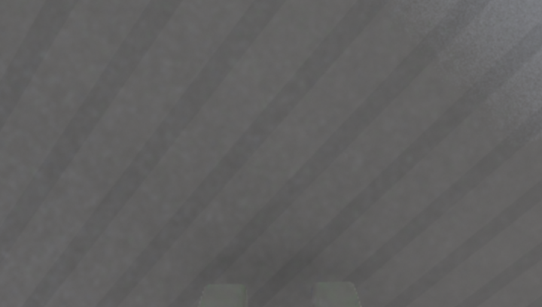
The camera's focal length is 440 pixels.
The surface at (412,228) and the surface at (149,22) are 3 in apart.
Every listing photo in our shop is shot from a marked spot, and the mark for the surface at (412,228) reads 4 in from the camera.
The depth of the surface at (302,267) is 4 in.
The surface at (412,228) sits 4 in from the camera.
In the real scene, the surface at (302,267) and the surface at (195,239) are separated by 1 in, point to point.
